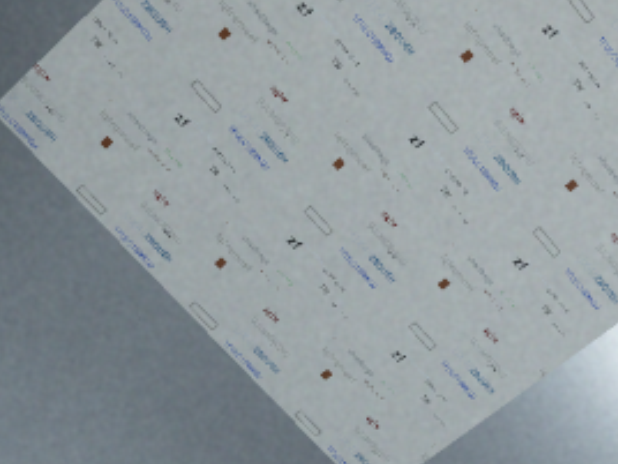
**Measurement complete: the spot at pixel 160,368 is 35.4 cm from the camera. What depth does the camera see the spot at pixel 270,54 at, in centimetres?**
The camera depth at the spot at pixel 270,54 is 31 cm.

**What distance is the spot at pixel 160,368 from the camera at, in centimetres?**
Seen from the camera, the spot at pixel 160,368 lies at a depth of 35.4 cm.

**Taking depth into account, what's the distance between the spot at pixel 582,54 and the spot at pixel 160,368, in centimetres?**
Measured in 3D, the distance from the spot at pixel 582,54 to the spot at pixel 160,368 is 20.1 cm.

